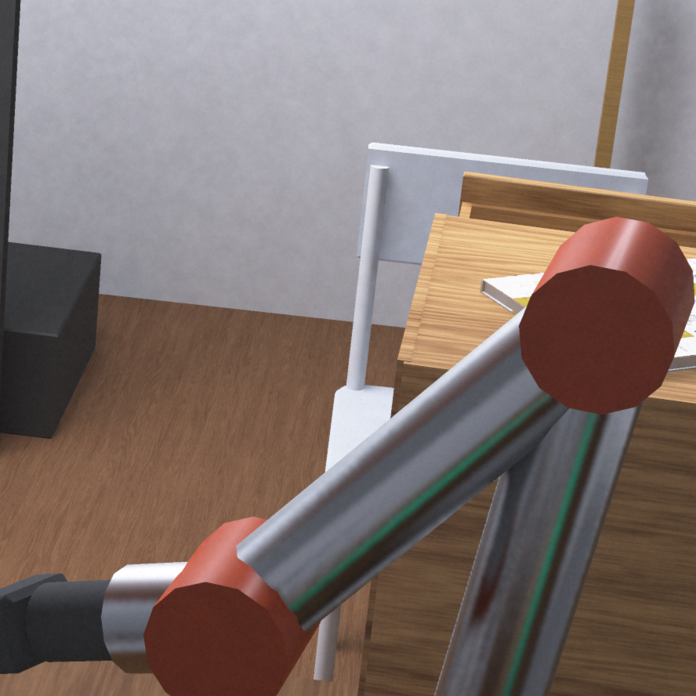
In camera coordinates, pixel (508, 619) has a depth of 1.28 m.
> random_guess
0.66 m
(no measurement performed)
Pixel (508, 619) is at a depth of 1.28 m.
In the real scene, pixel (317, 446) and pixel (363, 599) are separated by 0.63 m, point to point.
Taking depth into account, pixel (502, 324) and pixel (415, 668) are 0.23 m apart.
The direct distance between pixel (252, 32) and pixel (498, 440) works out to 3.87 m.
